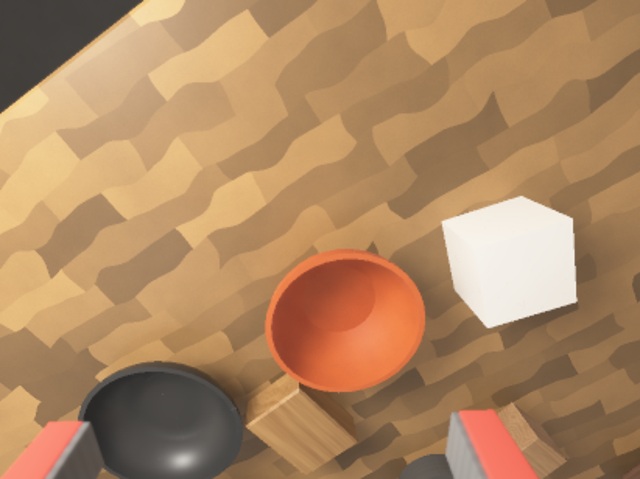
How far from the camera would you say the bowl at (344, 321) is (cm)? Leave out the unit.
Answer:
24.8
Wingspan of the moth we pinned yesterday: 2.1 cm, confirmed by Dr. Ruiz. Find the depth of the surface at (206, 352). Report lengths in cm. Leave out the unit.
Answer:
25.3
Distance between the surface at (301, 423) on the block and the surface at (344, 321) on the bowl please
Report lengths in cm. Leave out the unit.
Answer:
6.9
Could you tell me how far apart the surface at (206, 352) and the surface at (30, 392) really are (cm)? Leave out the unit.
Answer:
11.7
